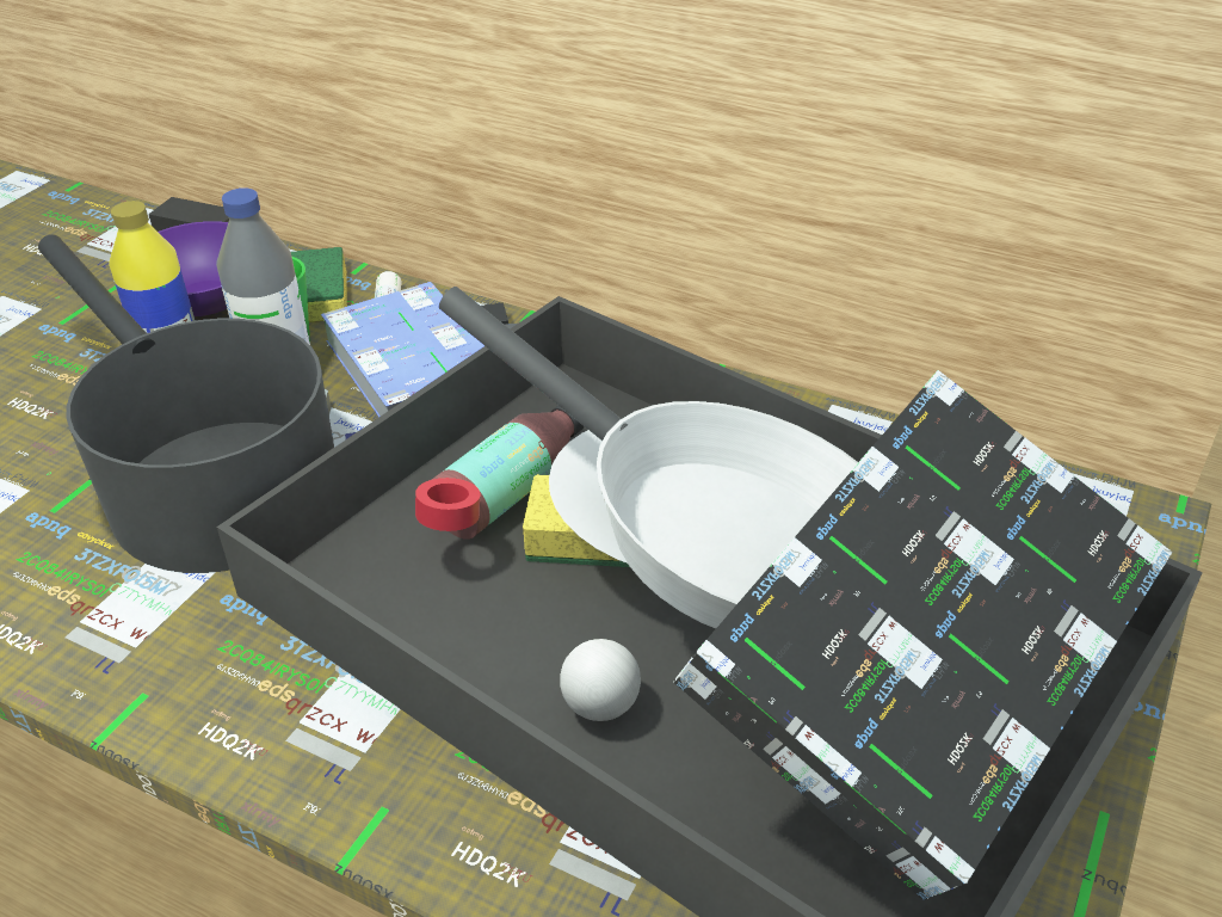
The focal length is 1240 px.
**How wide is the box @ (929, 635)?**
about 19.1 cm

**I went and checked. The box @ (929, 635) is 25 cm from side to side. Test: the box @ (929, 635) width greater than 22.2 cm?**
yes

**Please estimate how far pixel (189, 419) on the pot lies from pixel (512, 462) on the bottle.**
about 42.2 cm

